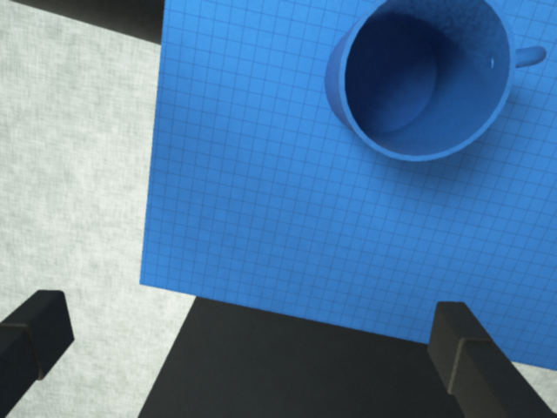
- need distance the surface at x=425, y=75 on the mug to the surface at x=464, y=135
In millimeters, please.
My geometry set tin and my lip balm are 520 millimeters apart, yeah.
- 104 millimeters
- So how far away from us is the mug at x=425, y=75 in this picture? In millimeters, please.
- 289 millimeters
